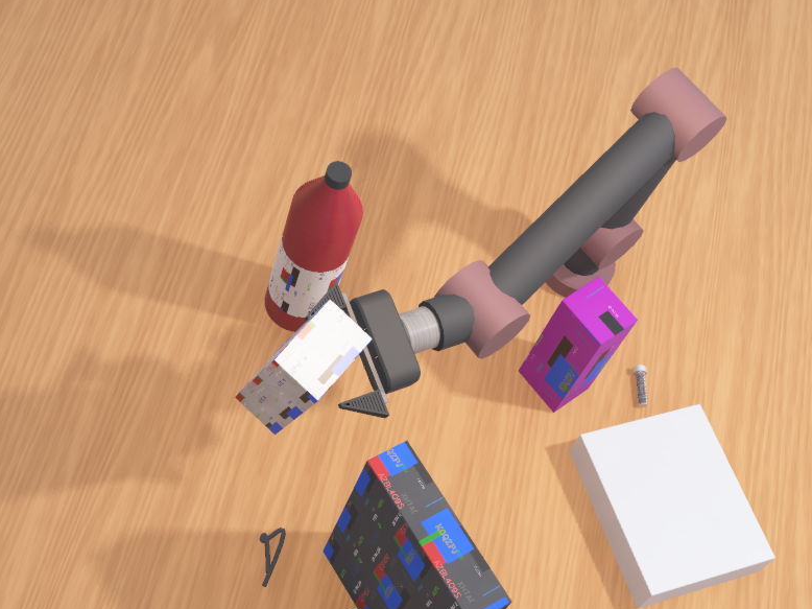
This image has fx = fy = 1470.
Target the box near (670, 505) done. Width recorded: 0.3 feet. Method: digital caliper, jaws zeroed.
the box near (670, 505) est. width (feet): 0.3
